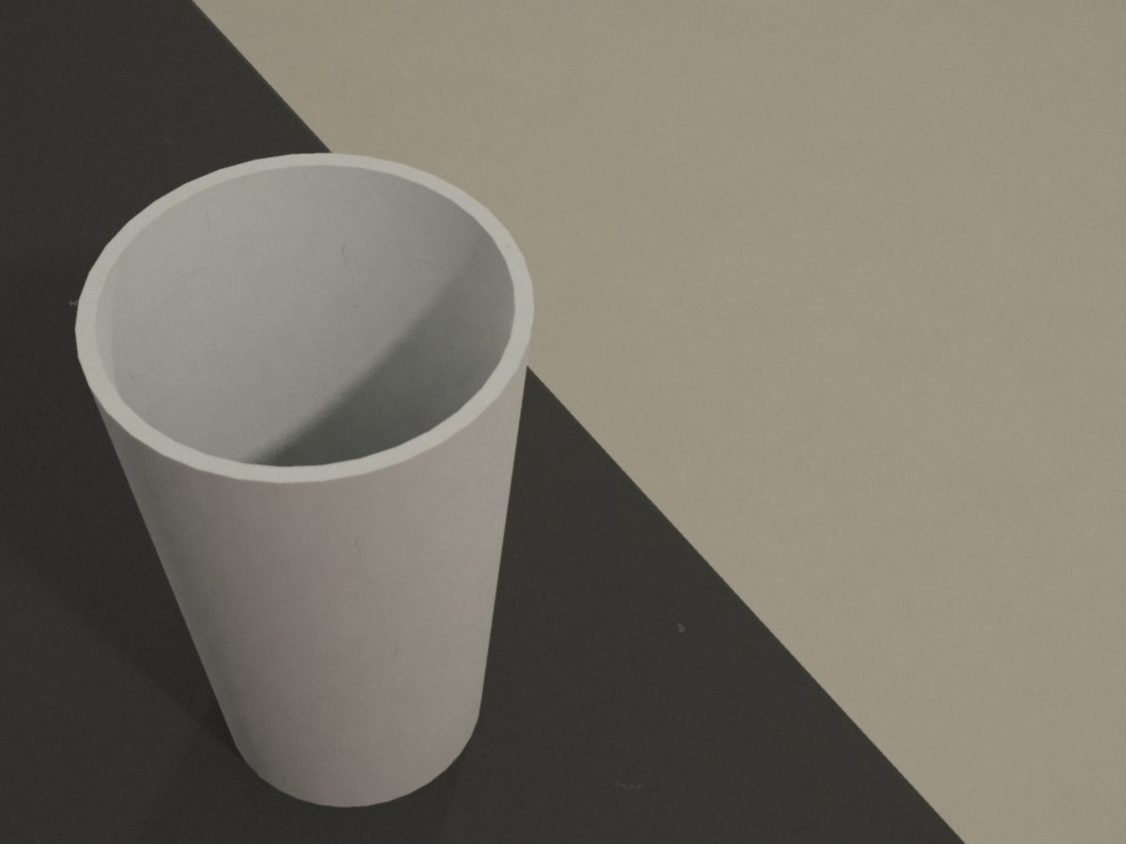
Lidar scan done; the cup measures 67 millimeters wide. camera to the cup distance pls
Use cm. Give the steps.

Physical size: about 6.7 cm (your figure)
Edge pixels: (155, 546), (522, 396)
Size in the image = sqrt((522 - 155)^2 + (546 - 396)^2) = 396 px
Focal length: about 2070 px
Depth = focal length * physical size / size in the image = 2070 * 6.7 / 396 = 35.0 cm
